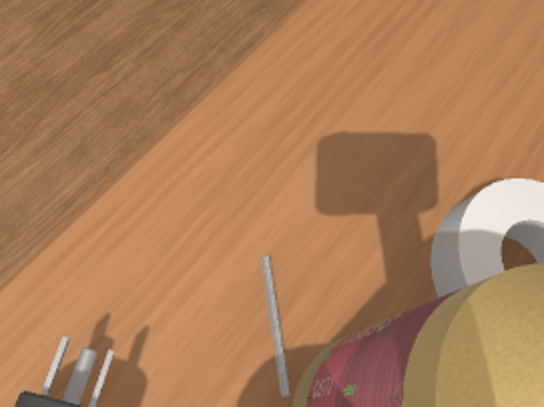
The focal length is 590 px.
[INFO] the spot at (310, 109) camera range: 234 mm
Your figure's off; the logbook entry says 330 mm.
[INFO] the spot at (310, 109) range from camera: 330 mm
